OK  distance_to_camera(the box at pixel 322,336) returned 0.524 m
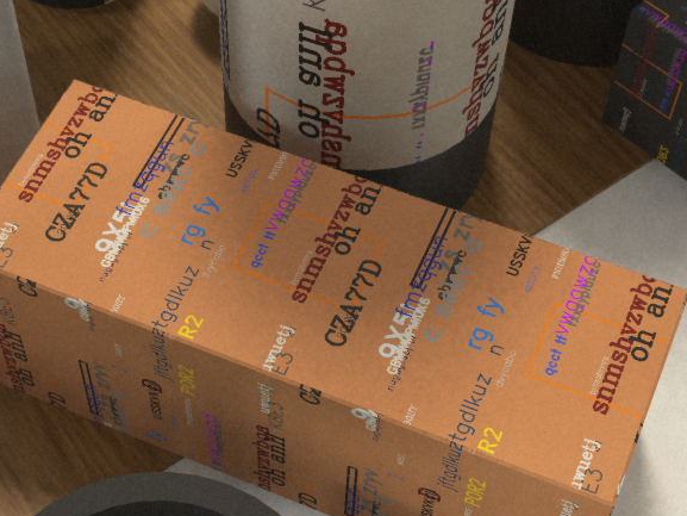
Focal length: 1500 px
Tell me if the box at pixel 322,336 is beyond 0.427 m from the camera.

Yes

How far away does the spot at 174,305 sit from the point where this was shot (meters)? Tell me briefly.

The range from the camera to the spot at 174,305 is 0.529 m.

